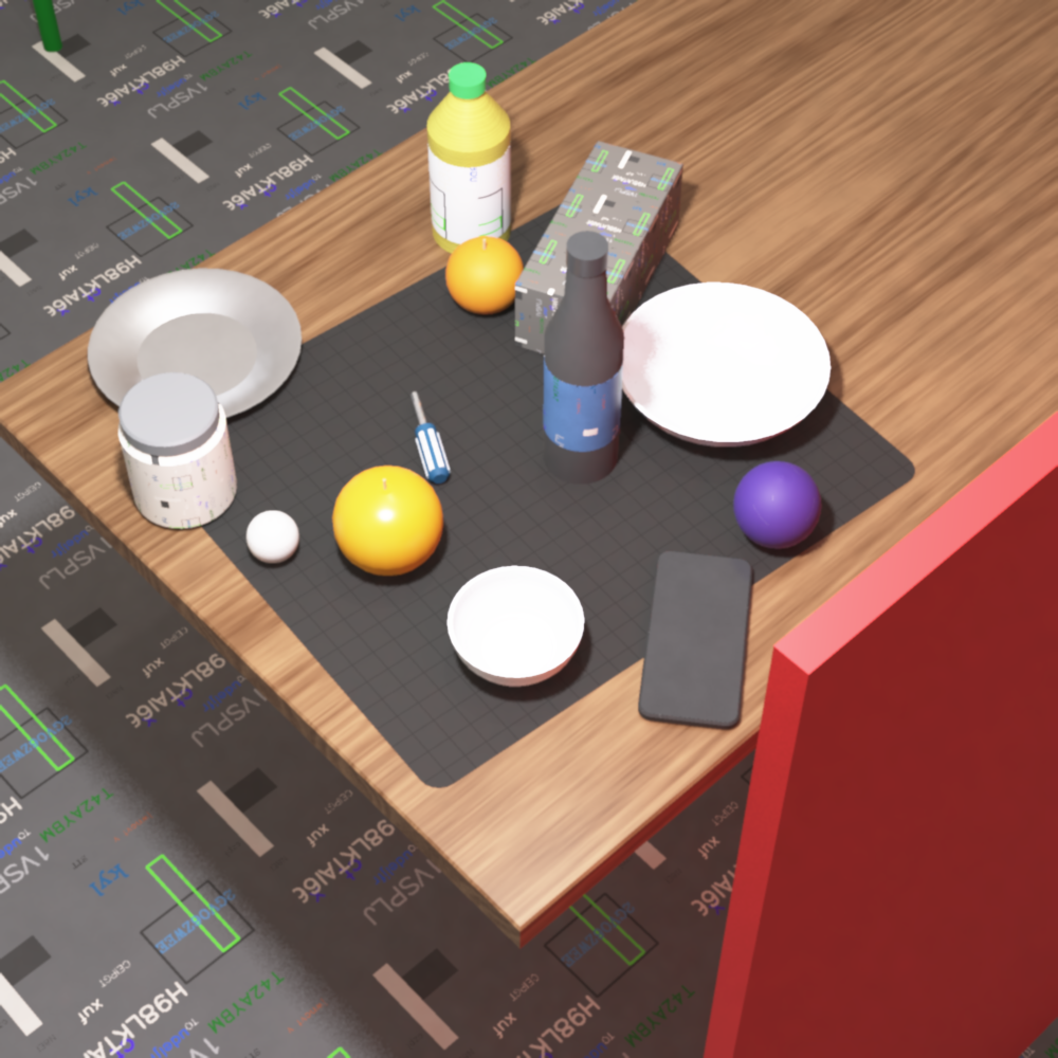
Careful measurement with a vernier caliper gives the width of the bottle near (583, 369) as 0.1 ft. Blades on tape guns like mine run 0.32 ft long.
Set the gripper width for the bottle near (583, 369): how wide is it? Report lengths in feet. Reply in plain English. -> 0.1 ft
